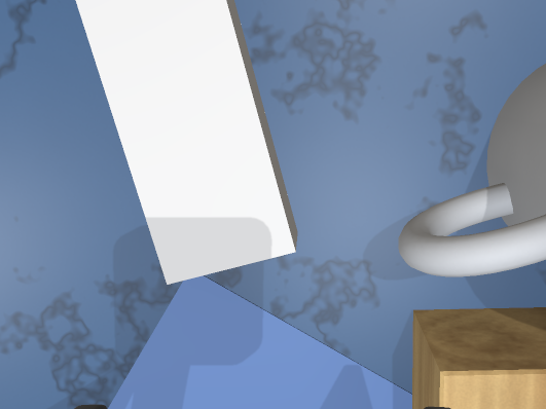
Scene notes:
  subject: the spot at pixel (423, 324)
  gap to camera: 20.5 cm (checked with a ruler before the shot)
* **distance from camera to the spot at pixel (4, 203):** 22.1 cm.
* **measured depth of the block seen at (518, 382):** 17 cm.
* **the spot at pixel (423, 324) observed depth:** 20.5 cm.
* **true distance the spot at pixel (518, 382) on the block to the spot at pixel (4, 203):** 17 cm.
